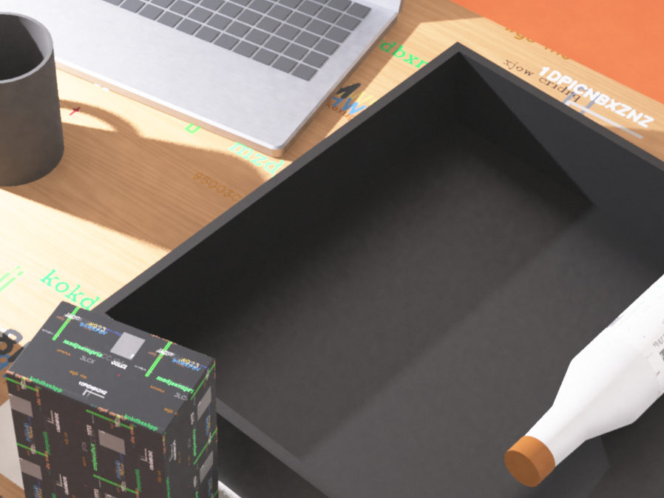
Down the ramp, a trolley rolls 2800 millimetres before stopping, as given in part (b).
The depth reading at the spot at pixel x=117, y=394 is 1069 millimetres.
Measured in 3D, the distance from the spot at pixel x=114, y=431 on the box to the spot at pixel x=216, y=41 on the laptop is 536 millimetres.
